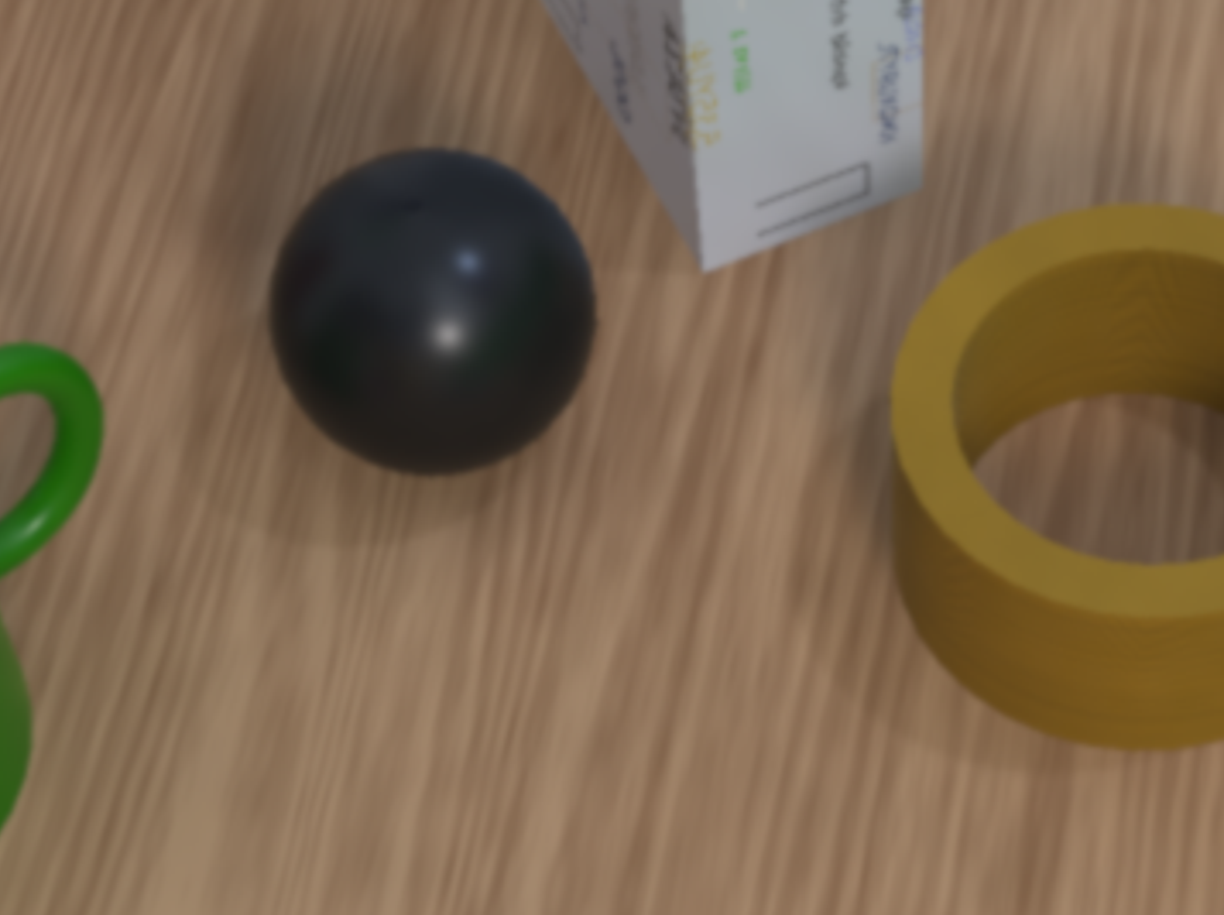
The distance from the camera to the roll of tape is 737 mm.
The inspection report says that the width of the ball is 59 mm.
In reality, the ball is 59 mm wide.
